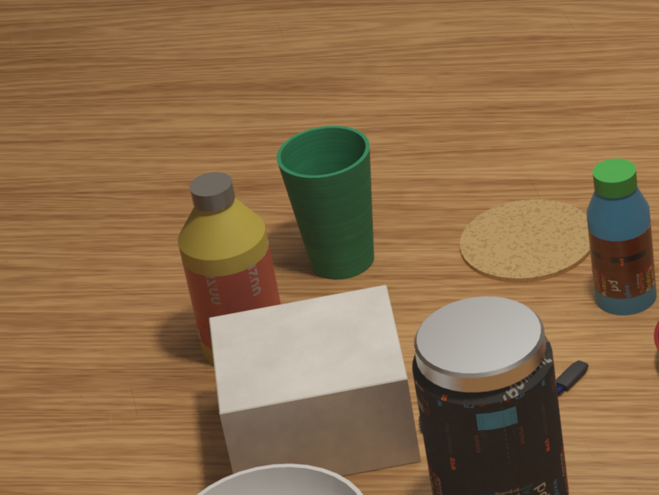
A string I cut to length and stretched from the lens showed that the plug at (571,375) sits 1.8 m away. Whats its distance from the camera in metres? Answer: 1.8 m.
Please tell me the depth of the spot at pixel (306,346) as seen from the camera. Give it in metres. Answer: 1.76 m.
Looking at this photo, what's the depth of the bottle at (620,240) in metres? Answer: 1.82 m.
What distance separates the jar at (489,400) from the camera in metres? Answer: 1.58 m.
